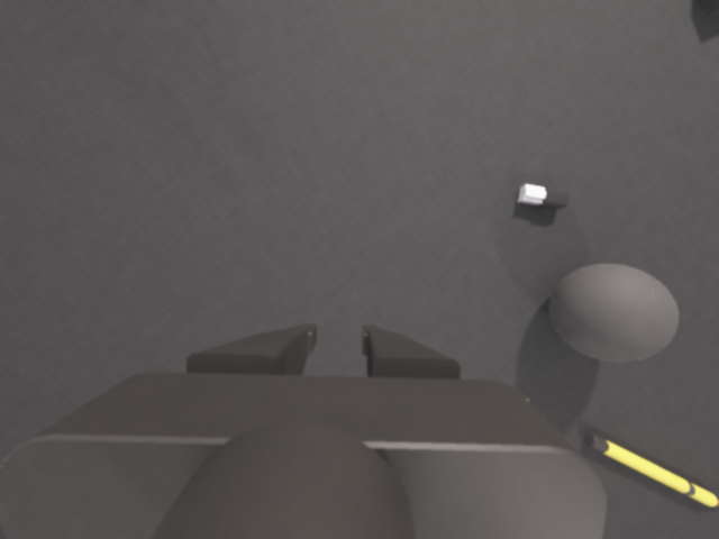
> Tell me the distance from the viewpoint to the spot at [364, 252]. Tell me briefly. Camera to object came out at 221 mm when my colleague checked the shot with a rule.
According to the information above, 221 mm.
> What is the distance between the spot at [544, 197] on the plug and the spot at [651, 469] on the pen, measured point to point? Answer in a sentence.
I get 240 mm.
